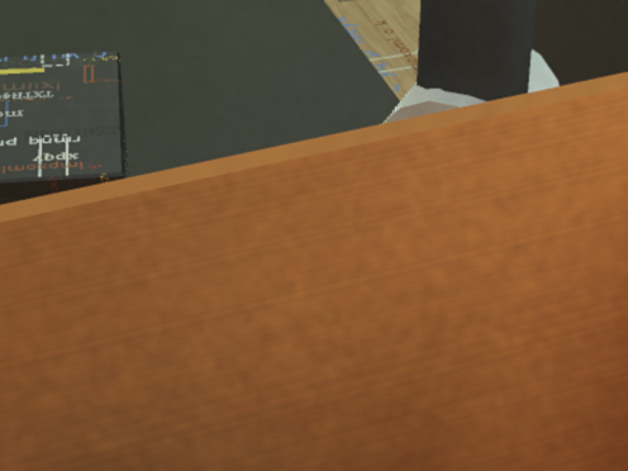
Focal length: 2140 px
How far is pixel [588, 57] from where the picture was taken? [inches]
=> Roughly 65.3 inches
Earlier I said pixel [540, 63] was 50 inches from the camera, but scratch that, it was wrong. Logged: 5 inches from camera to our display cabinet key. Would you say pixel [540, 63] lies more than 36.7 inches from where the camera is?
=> No
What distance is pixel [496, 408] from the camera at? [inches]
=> Roughly 25 inches
